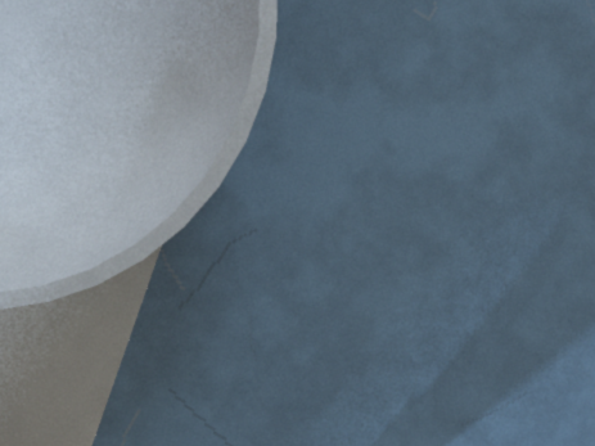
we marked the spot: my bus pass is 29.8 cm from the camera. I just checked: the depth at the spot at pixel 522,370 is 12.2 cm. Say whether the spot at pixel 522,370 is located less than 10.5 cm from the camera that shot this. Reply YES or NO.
NO
